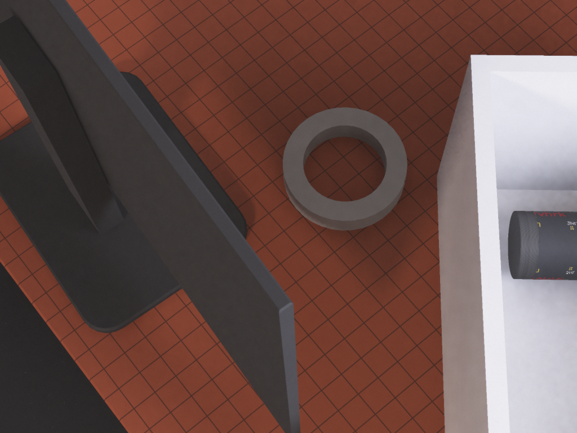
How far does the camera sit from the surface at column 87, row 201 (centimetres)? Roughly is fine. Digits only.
87
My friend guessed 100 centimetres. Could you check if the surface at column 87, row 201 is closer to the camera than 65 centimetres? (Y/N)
N.
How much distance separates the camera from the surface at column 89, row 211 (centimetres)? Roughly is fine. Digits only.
88
